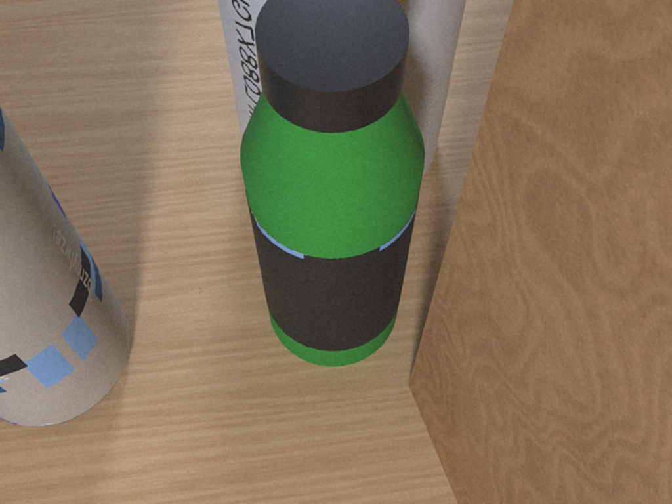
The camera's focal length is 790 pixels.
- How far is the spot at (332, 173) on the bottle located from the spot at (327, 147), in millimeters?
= 7
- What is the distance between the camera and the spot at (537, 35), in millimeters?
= 105
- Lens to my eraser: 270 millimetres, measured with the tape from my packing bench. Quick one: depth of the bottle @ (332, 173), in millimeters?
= 168
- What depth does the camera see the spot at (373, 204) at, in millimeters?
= 177
